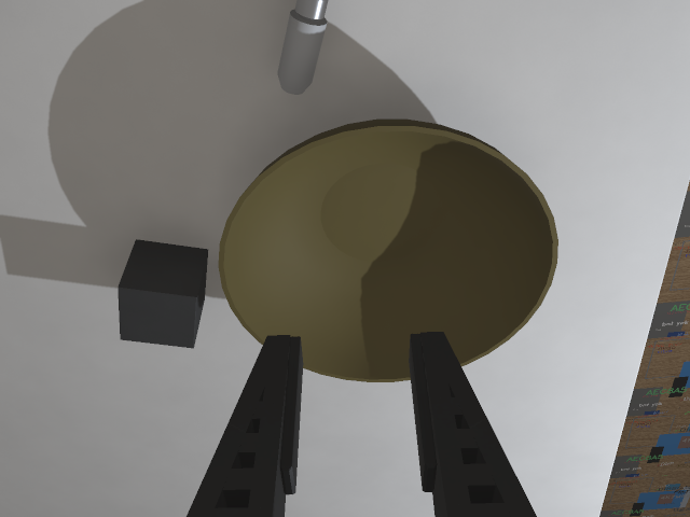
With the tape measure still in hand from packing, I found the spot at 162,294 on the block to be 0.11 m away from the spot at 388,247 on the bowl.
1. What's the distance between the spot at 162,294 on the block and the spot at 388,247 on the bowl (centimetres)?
11 centimetres
